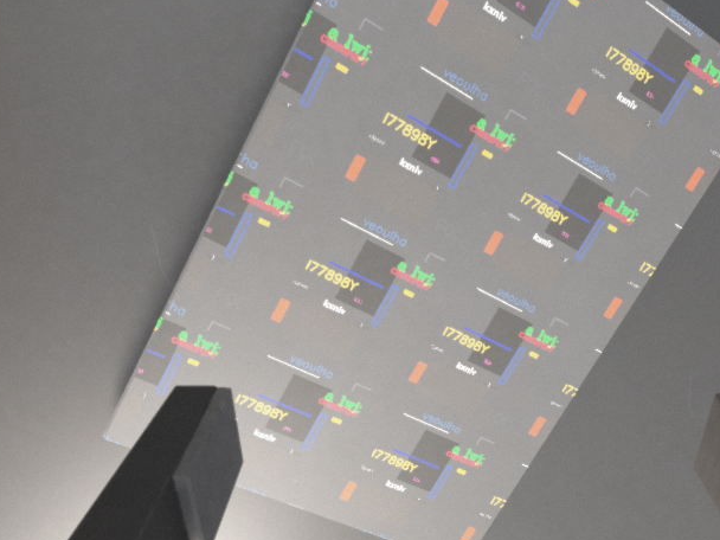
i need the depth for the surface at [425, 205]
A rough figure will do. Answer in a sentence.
Its depth is about 19 cm.
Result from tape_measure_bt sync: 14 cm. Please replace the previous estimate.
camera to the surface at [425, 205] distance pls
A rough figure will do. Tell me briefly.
From what you told me, 14 cm.
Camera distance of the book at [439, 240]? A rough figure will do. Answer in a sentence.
The camera is 14 cm from the book at [439, 240].
